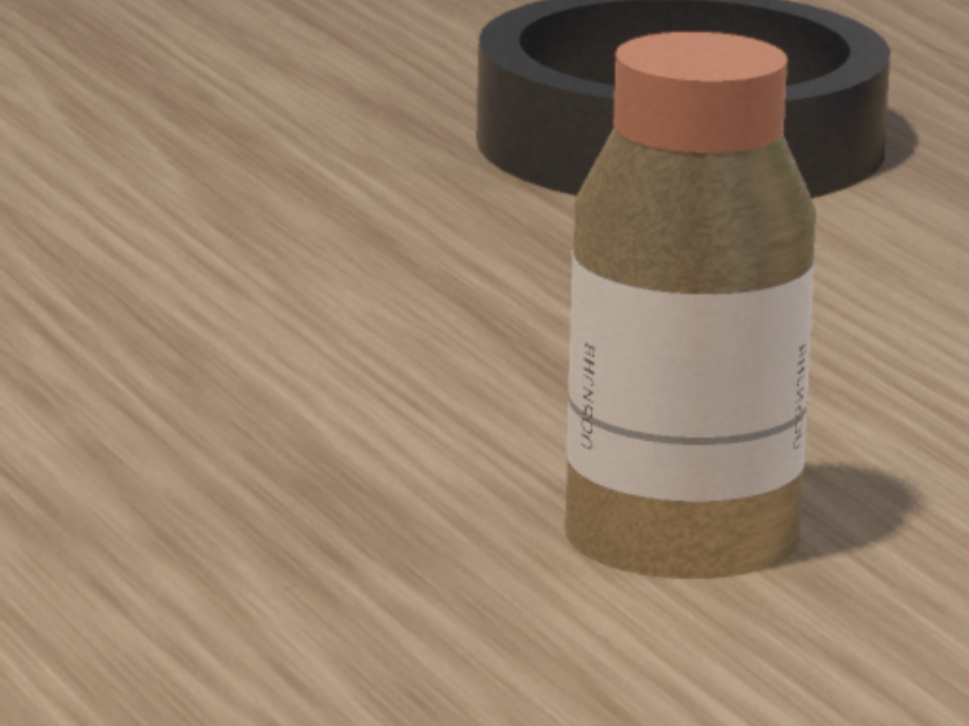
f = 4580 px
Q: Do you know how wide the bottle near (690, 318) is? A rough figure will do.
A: 4 cm.
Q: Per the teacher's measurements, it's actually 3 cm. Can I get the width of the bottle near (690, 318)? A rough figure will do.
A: 3 cm.
